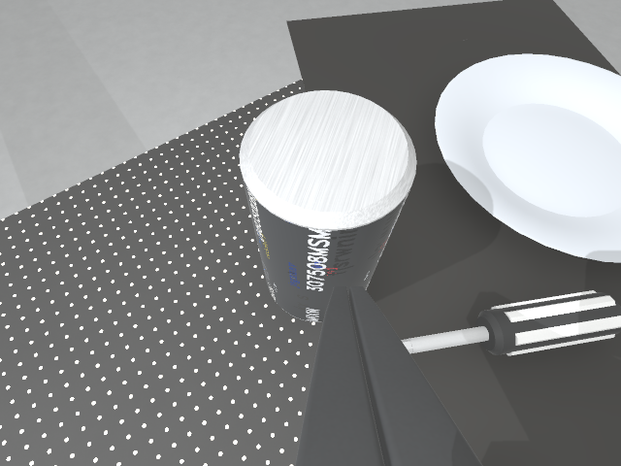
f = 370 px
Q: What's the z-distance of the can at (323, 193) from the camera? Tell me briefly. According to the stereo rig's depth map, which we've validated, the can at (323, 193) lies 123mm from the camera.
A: Using the given value, 123mm.
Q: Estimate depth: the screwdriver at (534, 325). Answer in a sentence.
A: It's 200mm away.
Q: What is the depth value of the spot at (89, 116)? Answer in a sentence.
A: That's 1519mm.
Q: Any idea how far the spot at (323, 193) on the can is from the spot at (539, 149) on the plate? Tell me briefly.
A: 252mm
